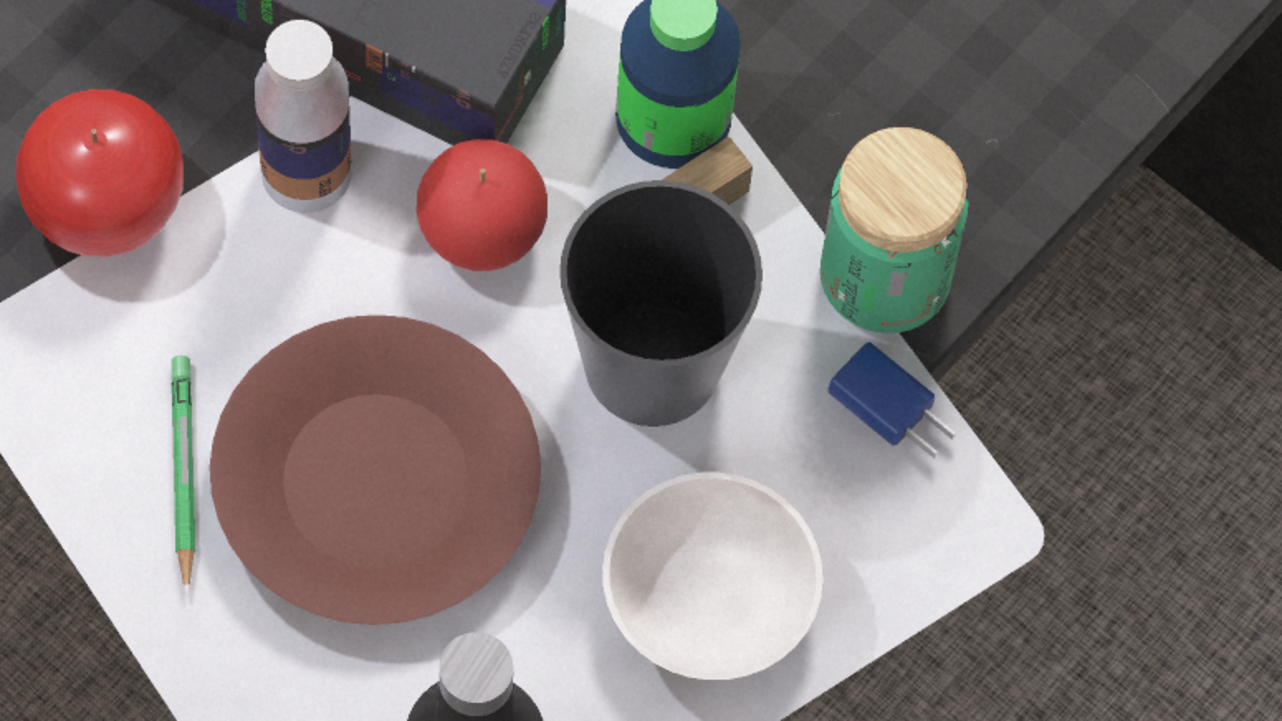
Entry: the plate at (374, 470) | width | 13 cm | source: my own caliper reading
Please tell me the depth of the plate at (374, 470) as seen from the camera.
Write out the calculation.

True size = 13.0 cm (as stated)
Endpoints: (210, 469), (540, 469)
Size in pixels = 540 - 210 = 330 px
Focal length: about 4990 px
Depth = focal length * true size / size in pixels = 4990 * 13.0 / 330 = 196.6 cm
